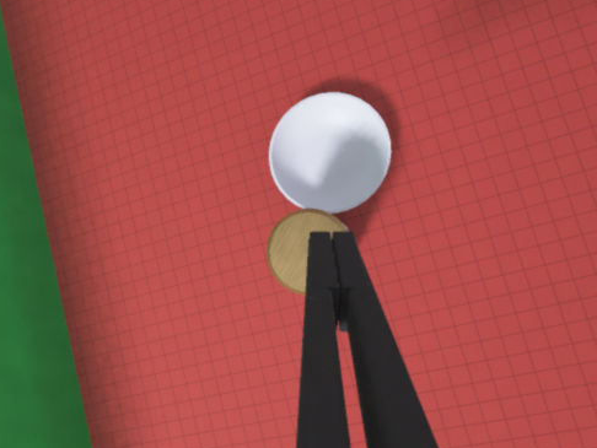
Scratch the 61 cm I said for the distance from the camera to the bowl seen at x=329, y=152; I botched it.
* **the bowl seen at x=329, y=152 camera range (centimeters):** 35
